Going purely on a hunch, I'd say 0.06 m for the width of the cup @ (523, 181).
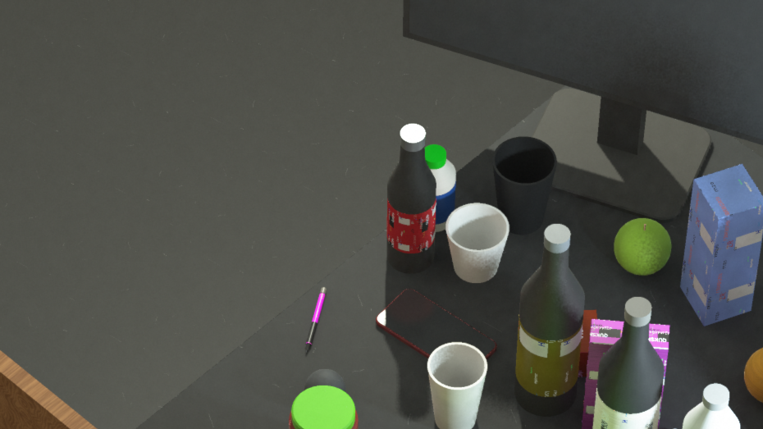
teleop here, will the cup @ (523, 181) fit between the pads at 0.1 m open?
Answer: Yes
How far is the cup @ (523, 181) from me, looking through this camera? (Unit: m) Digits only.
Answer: 4.07
